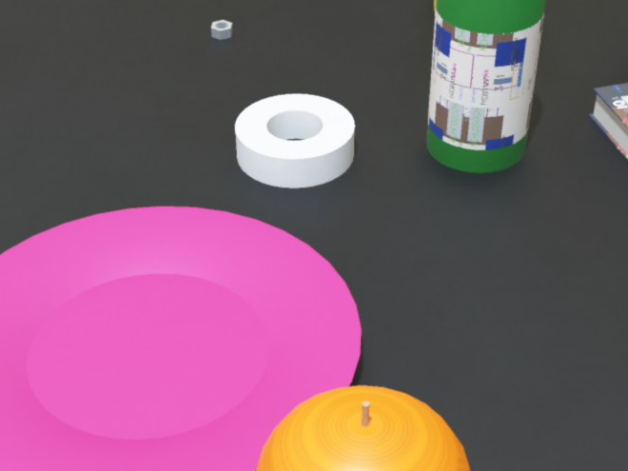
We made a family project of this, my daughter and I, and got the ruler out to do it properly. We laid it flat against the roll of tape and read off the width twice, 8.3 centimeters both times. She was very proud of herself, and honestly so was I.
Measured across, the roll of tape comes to 8.3 centimeters.
